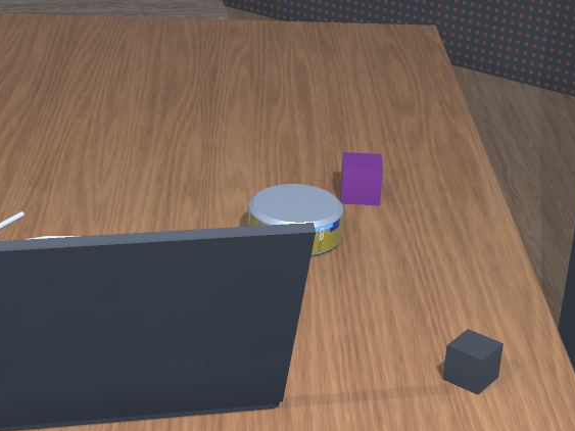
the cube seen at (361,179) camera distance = 47.8 inches.
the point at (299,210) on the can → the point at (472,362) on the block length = 9.9 inches.
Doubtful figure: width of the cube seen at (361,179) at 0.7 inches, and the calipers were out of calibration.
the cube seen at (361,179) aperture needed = 1.5 inches.
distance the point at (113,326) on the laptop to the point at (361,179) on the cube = 17.6 inches.
